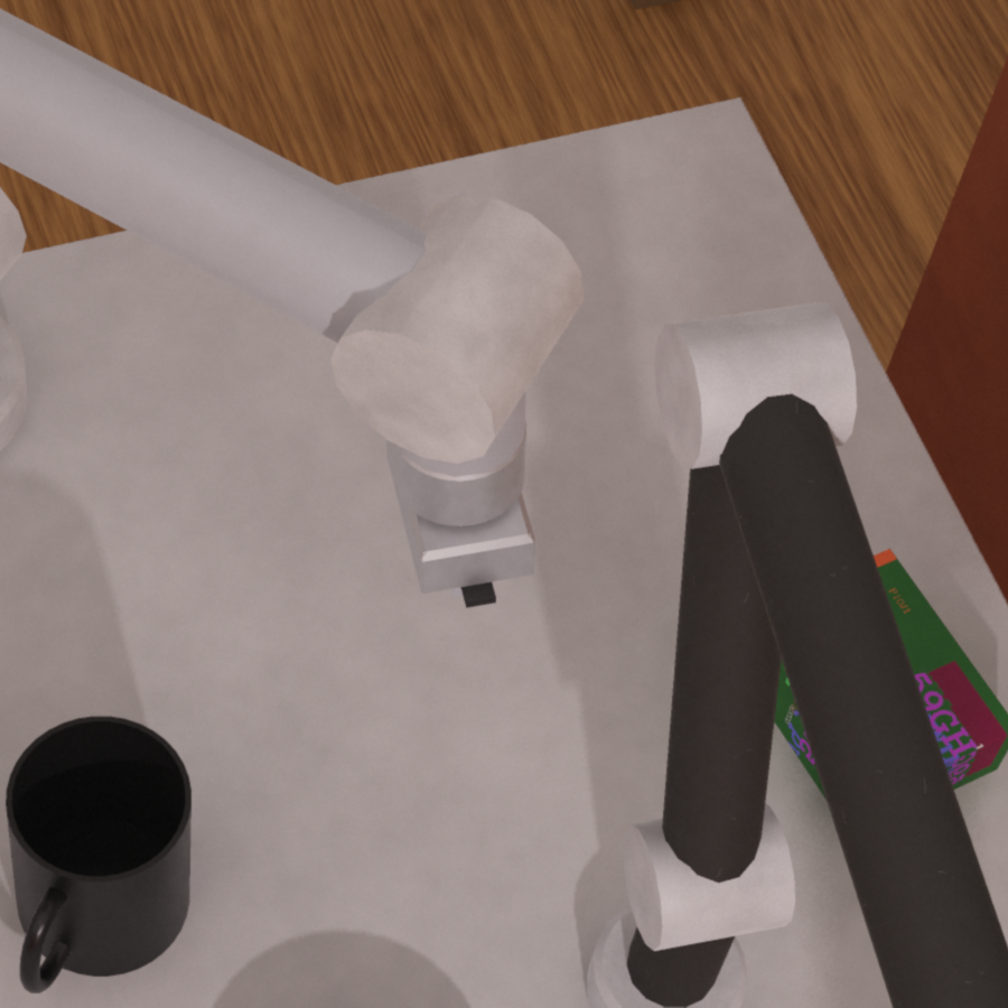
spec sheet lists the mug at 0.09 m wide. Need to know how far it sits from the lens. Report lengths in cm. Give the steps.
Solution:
Real span ≈ 9.0 cm (given)
Endpoints: (11, 858), (189, 844)
Apparent span = √((189 − 11)² + (858 − 844)²) = 179 px
Focal length ≈ 2680 px
Distance from the camera = focal length × real span ÷ apparent span = 2680 × 9.0 ÷ 179 = 134.7 cm
